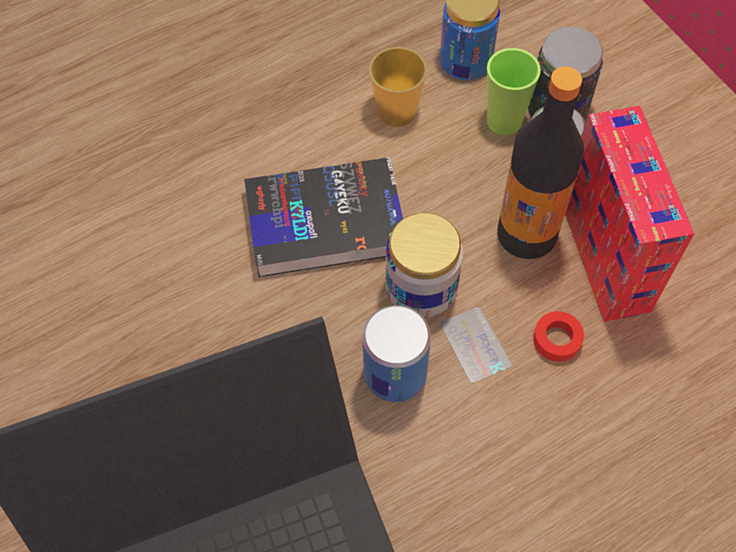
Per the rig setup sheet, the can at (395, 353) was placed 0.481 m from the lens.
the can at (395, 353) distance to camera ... 0.481 m
